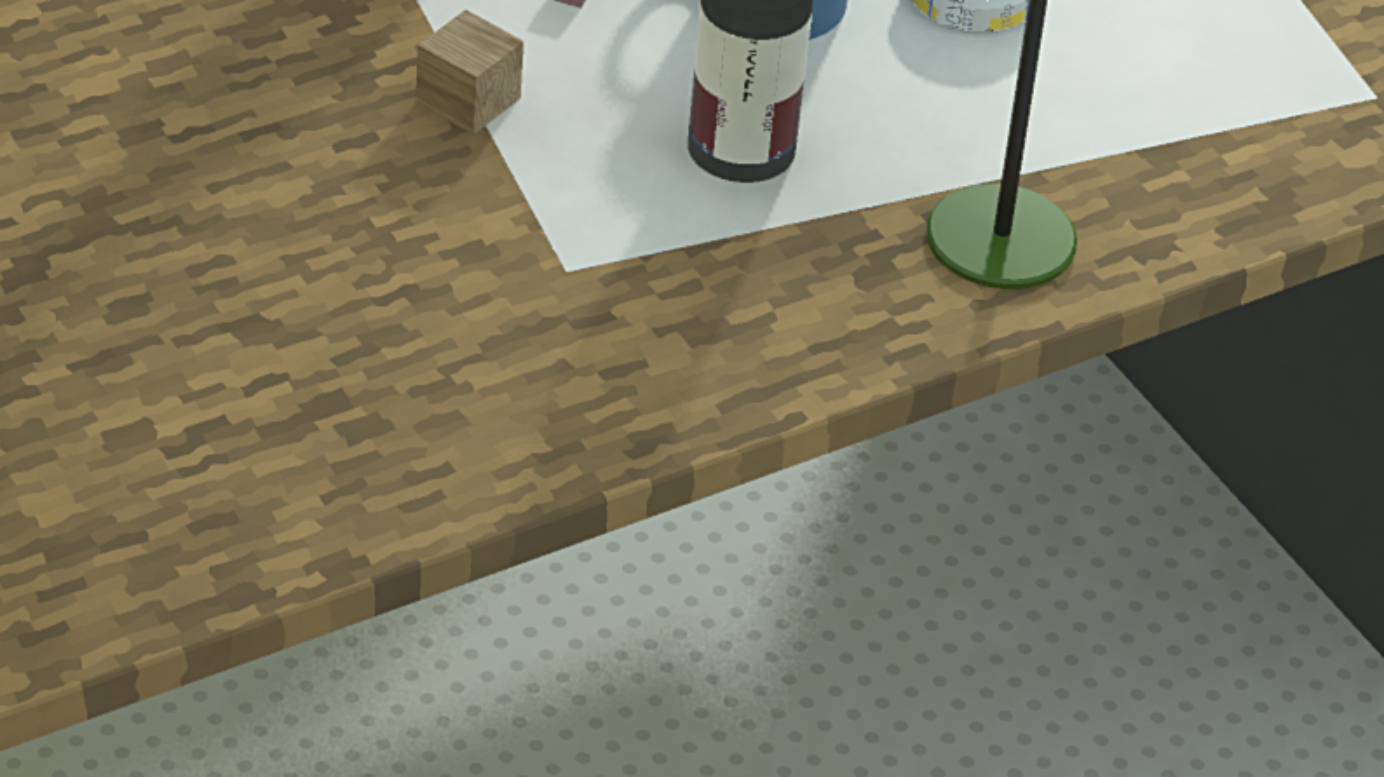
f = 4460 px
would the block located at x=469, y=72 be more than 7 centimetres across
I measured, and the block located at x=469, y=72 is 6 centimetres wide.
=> nope
